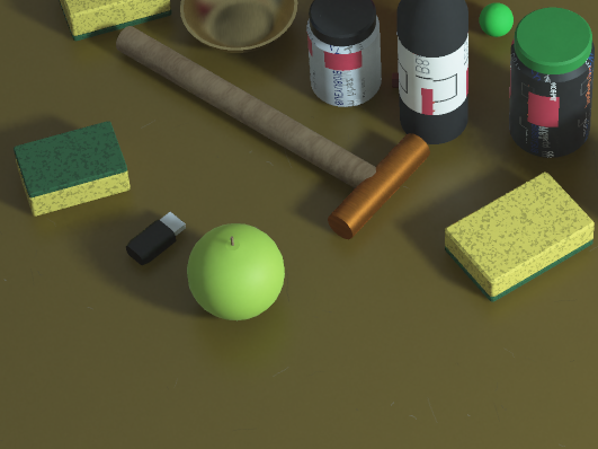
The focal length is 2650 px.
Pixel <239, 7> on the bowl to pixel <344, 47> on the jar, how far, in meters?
0.17 m.

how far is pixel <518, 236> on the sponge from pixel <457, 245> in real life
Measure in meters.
0.05 m.

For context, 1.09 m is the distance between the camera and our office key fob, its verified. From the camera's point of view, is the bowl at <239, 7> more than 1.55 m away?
Yep.

